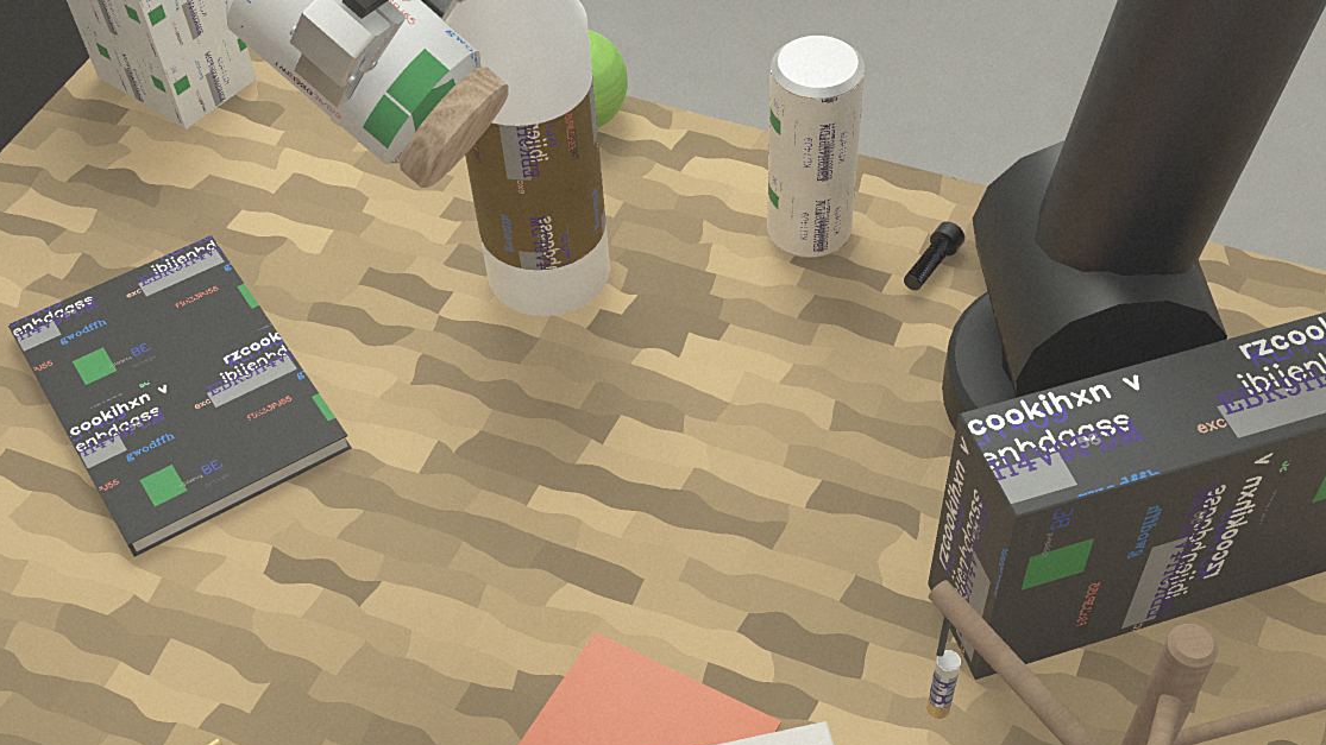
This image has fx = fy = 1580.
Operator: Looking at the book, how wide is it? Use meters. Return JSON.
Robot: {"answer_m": 0.131}
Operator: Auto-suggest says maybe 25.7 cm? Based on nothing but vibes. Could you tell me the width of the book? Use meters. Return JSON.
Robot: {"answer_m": 0.131}
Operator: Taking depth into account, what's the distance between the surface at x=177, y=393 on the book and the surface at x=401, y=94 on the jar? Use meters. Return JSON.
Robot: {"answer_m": 0.337}
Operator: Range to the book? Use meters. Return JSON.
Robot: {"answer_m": 0.912}
